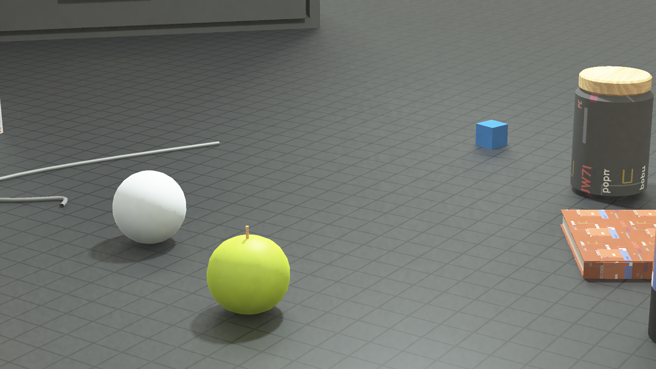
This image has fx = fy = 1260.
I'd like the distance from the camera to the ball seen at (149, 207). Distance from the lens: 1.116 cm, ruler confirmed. It looks closer to 1.116 m, so I'd double-check that 1.116 cm.
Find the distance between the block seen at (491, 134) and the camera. 1.434 m
